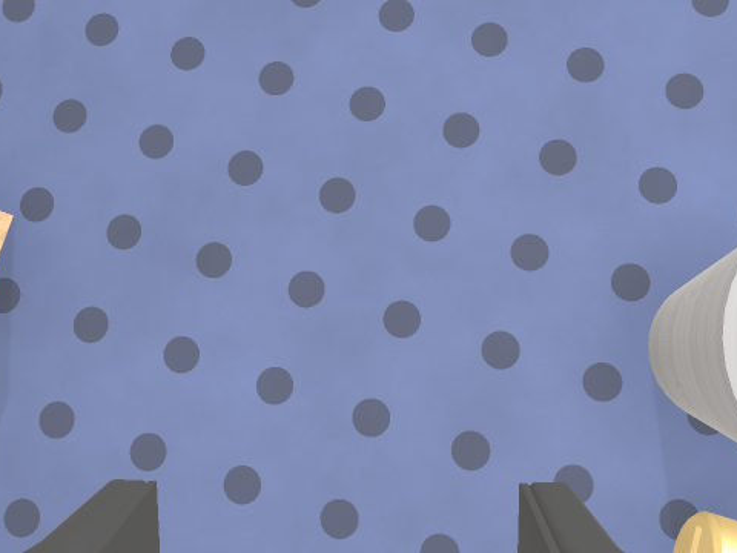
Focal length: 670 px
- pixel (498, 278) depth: 277 millimetres
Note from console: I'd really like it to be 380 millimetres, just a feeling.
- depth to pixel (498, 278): 277 millimetres
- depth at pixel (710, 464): 262 millimetres
